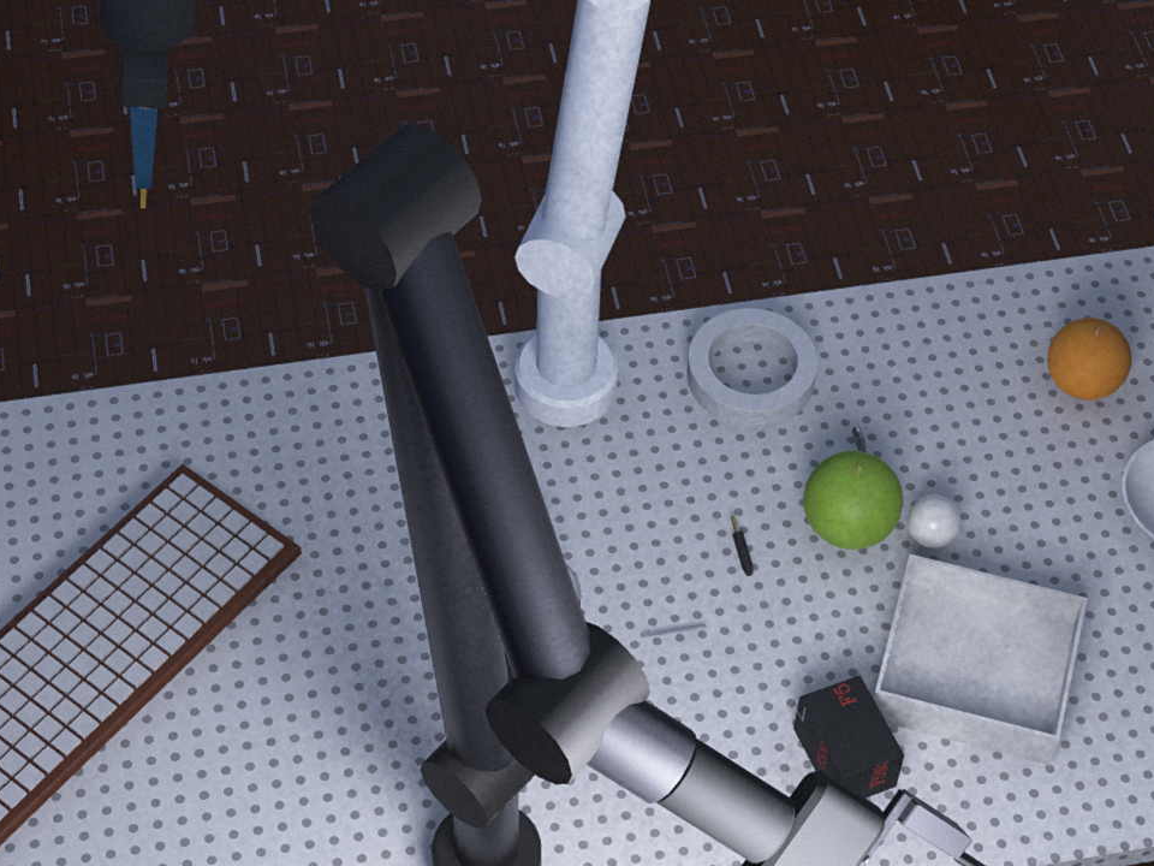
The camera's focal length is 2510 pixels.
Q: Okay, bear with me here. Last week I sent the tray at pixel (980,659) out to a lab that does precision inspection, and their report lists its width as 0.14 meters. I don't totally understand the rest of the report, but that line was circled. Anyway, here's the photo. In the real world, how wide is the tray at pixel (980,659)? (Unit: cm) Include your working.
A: Actual span ≈ 14.0 cm, as given
So the width is 14.0 cm.
